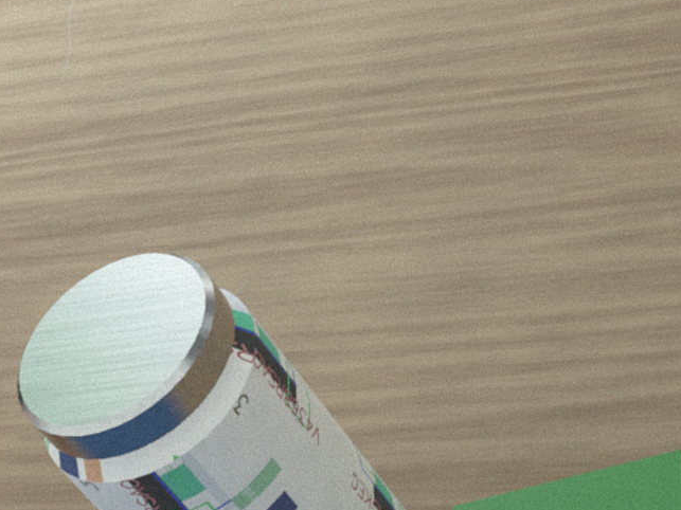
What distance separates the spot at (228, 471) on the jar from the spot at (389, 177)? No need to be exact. 25 centimetres
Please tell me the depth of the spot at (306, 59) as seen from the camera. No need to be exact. 93 centimetres
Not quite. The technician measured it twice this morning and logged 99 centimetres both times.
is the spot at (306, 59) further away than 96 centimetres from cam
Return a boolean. true
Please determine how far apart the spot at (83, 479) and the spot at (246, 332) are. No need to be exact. 6 centimetres
